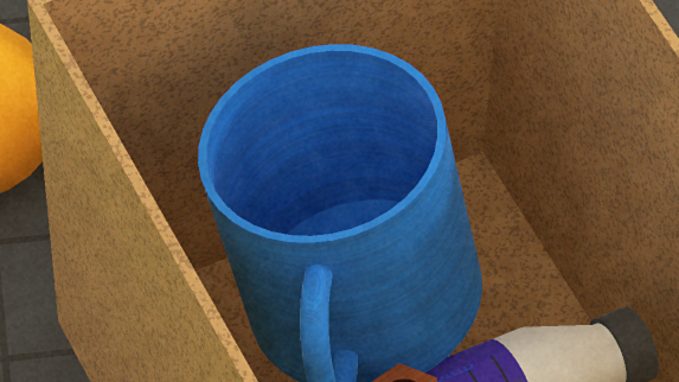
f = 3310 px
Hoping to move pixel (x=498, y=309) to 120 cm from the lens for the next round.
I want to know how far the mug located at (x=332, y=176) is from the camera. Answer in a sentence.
It's 125.4 cm away.
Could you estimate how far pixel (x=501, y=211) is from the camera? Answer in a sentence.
Pixel (x=501, y=211) sits about 139.1 cm away.
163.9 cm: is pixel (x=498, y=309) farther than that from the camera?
No.
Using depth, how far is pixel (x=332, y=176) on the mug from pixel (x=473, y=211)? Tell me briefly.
Somewhere around 14.9 cm.
